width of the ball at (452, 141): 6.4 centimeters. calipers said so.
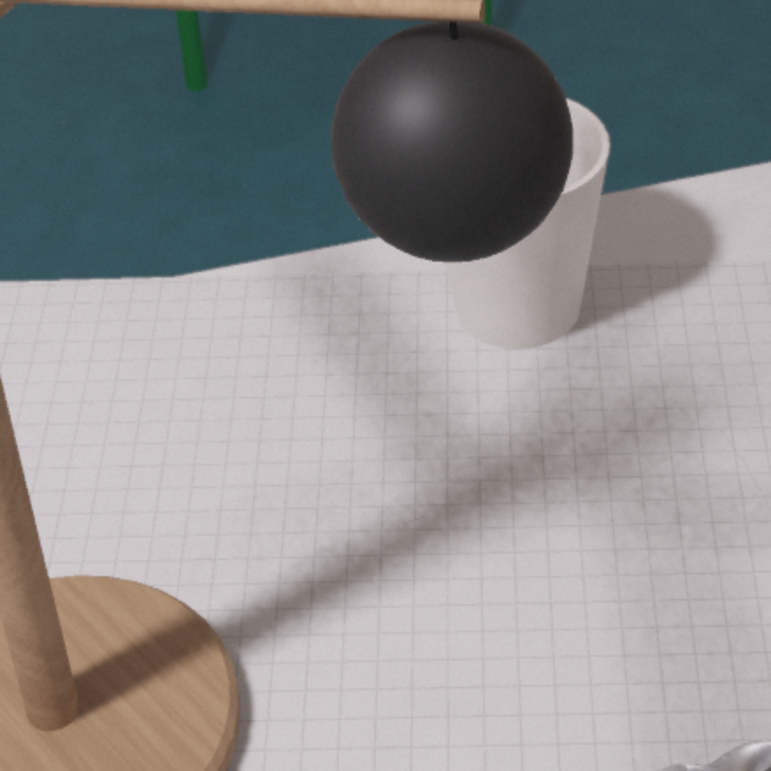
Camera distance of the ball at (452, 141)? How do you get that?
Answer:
True span ≈ 6.4 cm, as given
Edge pixels: (332, 142), (573, 142)
Span in the image = 573 - 332 = 241 px
Focal length ≈ 2030 px
Depth = focal length × true span / span in the image = 2030 × 6.4 / 241 = 53.9 cm
